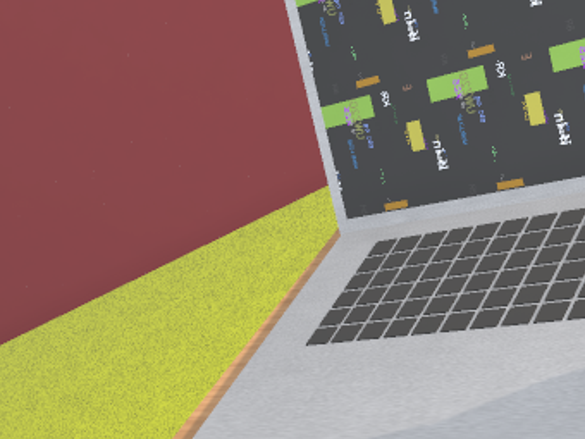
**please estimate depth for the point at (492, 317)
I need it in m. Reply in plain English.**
Depth: 0.67 m.

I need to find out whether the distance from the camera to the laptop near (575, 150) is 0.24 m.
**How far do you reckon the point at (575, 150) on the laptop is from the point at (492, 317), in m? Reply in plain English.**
I get 0.14 m.

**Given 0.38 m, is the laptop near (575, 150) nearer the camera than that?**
no

